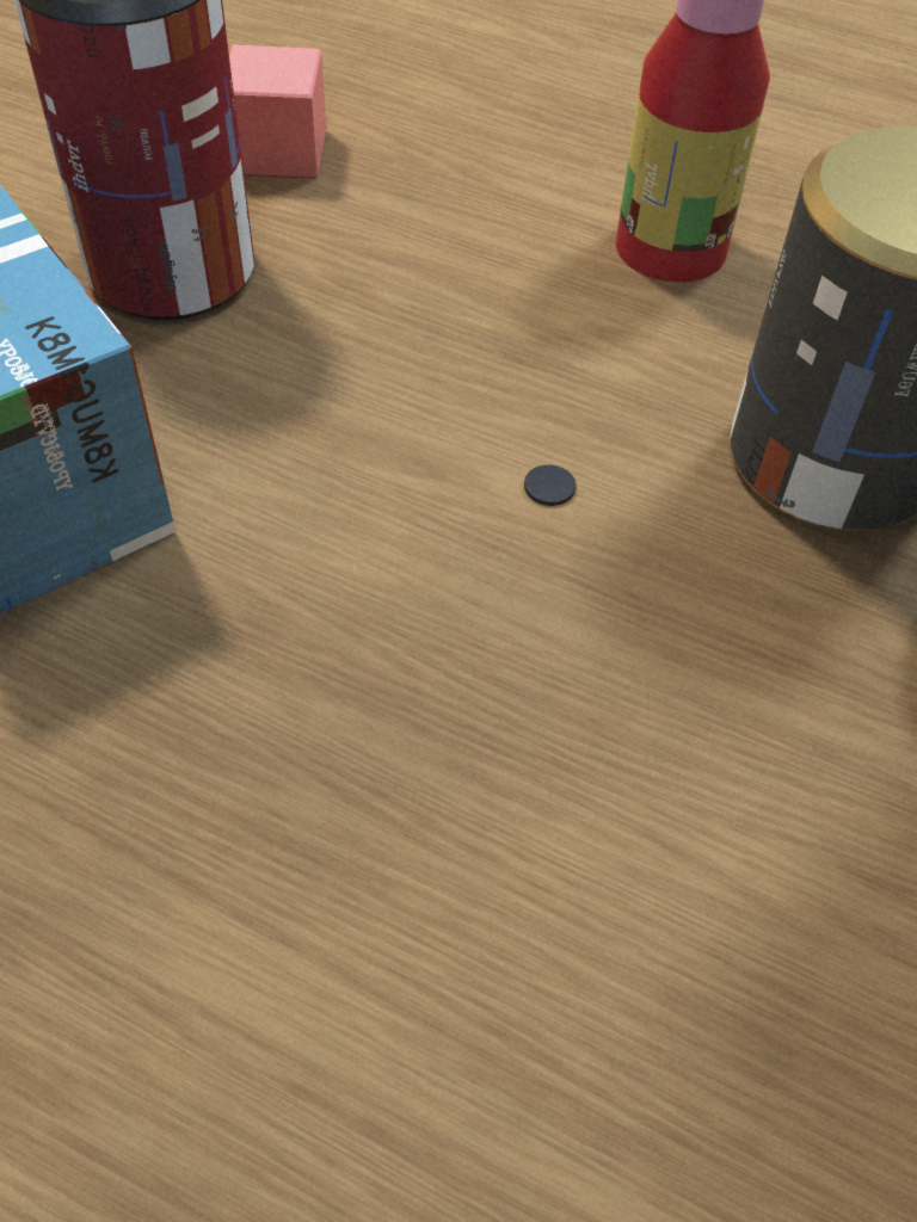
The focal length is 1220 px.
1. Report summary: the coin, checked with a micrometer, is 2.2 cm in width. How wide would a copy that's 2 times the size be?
4.4 cm.
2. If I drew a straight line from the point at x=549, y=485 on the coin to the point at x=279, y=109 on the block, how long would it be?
26.9 cm.
